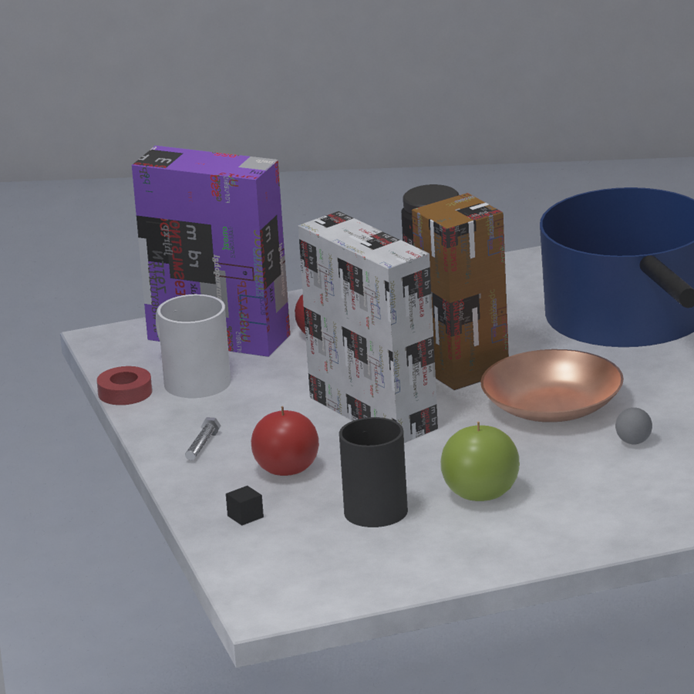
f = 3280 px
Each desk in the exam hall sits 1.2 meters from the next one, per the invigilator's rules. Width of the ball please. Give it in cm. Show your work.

Depth ≈ 352.8 cm
Edge pixels: (615, 425), (651, 425)
Apparent size = 651 - 615 = 36 px
Physical size = depth · apparent size / focal length = 352.8 · 36 / 3280 = 3.9 cm
